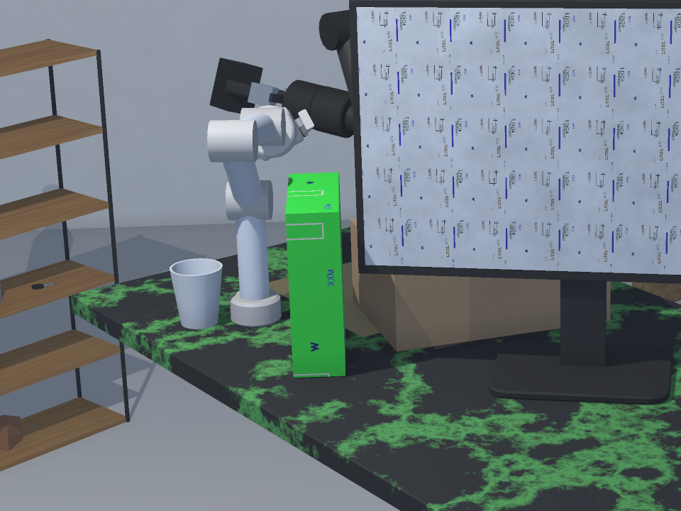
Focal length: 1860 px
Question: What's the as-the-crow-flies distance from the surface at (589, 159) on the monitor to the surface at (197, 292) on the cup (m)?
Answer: ~0.58m

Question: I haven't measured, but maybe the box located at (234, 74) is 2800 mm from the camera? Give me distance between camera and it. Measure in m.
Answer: Somewhere near 3.07m.

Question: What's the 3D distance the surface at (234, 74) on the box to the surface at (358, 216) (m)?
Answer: They're about 0.84m apart.

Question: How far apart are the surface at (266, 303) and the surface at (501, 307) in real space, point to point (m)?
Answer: I get 0.32m.

